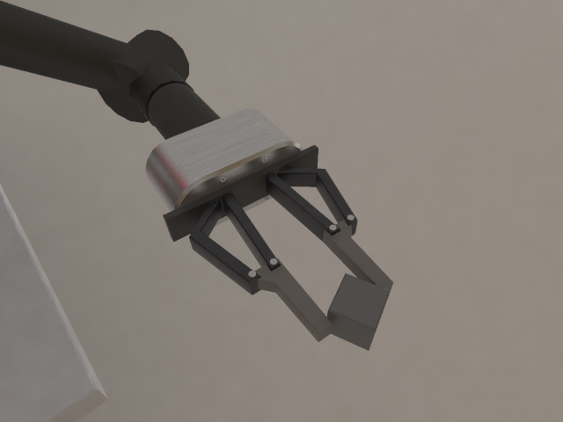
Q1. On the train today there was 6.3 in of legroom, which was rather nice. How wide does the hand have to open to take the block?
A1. 1 in

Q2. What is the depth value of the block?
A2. 8.2 in

